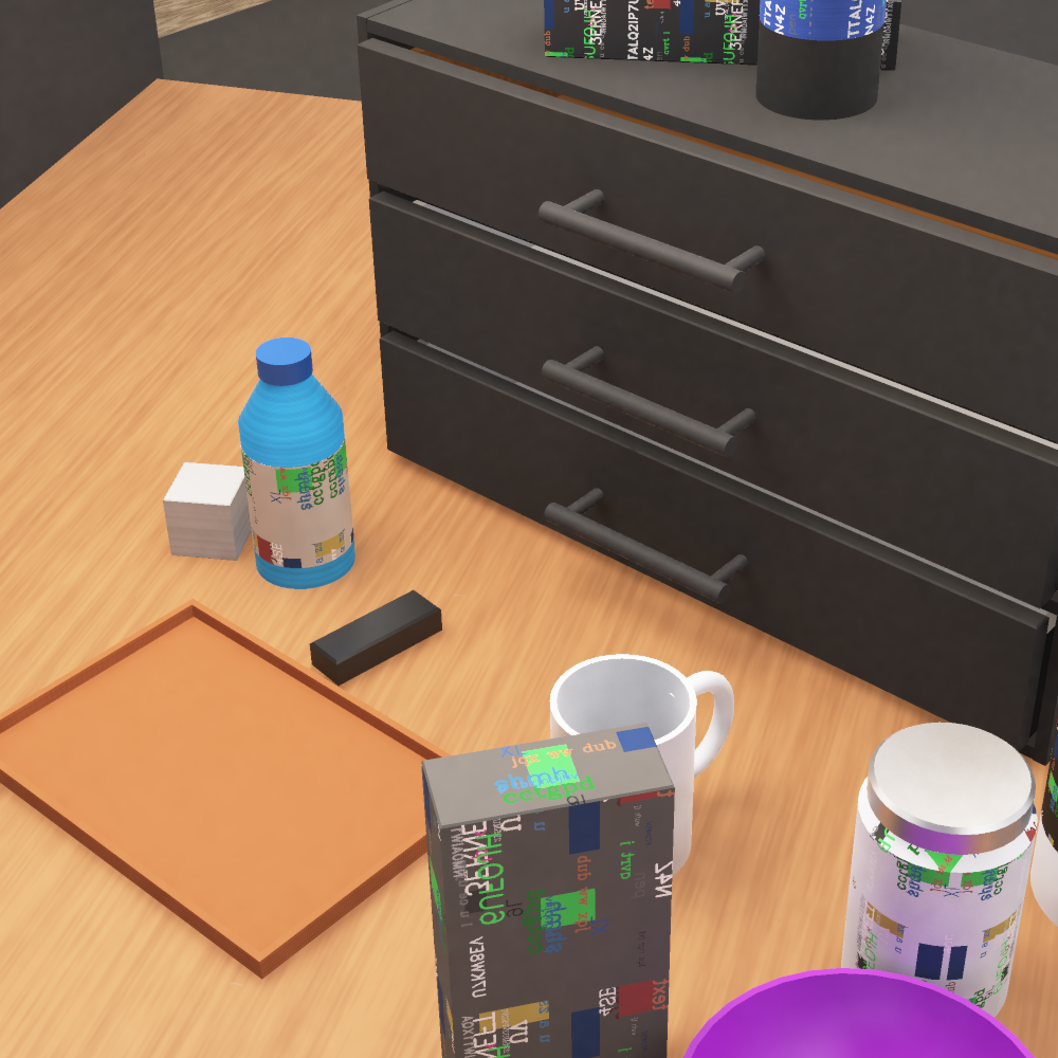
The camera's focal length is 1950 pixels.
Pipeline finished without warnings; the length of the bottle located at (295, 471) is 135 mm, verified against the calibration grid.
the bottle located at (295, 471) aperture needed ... 53 mm
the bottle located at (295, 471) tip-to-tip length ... 135 mm
